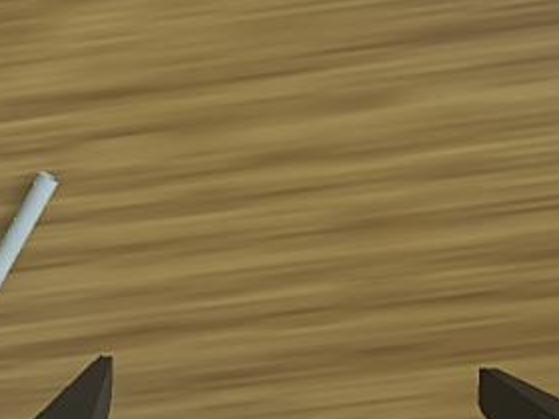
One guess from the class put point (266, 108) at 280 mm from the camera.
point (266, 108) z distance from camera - 123 mm
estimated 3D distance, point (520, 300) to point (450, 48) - 54 mm
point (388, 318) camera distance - 136 mm
